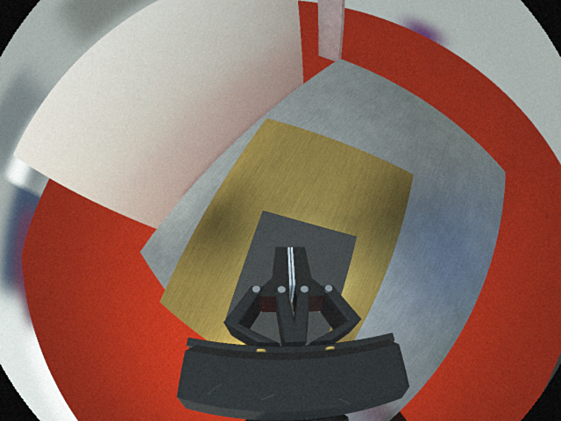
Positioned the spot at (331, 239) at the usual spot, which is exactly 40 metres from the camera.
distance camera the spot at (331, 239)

Roughly 0.34 metres. The 40 metres figure must have the wrong number or unit.

